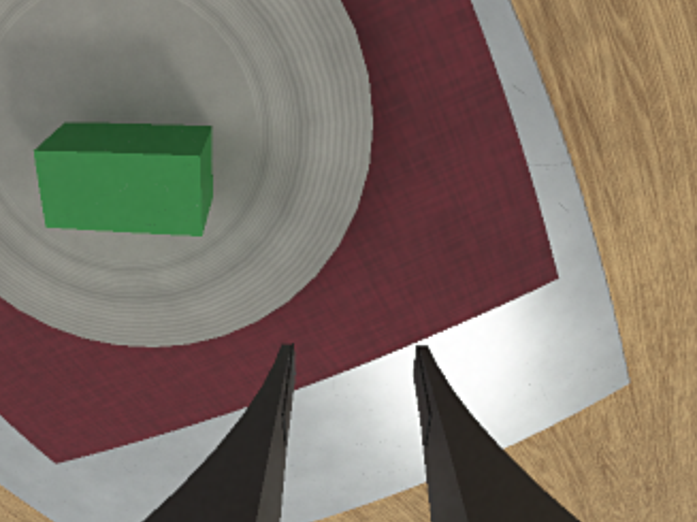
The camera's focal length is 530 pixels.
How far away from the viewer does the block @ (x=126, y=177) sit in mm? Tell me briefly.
Around 214 millimeters.
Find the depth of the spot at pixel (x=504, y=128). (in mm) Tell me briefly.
I'd estimate 264 millimeters.
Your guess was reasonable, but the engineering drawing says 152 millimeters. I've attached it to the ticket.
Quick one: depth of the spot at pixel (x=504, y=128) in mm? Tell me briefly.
Depth: 152 millimeters.
